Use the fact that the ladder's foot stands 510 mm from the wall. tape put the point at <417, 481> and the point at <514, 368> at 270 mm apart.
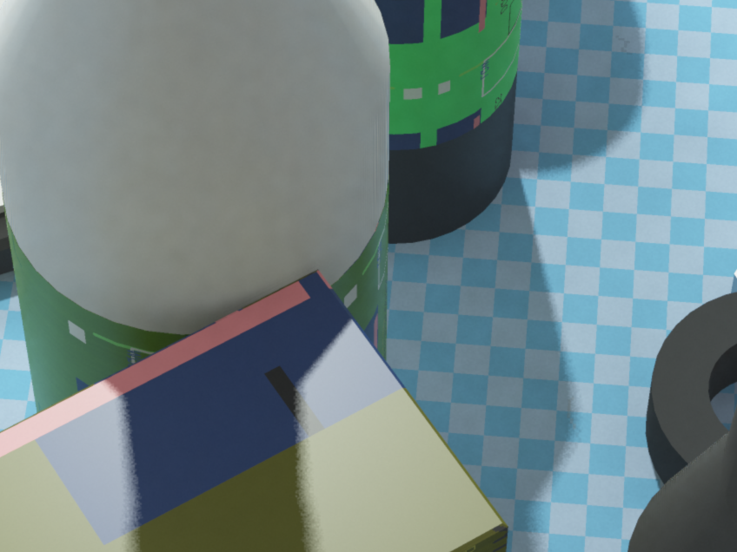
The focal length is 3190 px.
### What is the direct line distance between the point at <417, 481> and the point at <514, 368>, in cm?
27

